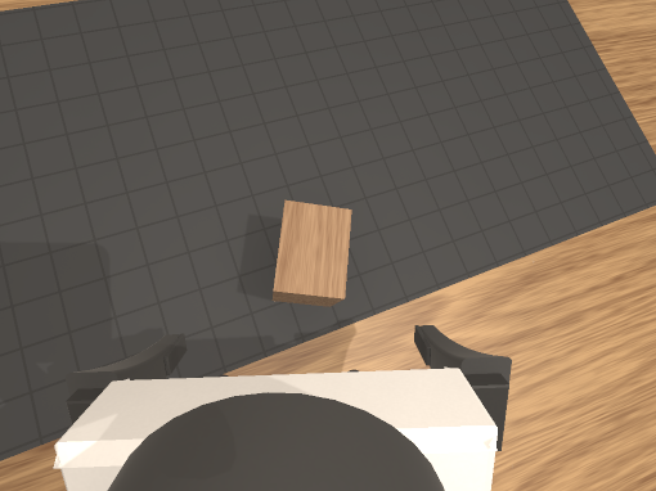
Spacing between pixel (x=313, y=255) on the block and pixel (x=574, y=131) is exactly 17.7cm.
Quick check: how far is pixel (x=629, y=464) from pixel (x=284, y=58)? 25.4cm
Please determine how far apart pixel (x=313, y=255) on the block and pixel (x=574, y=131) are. 17.7cm
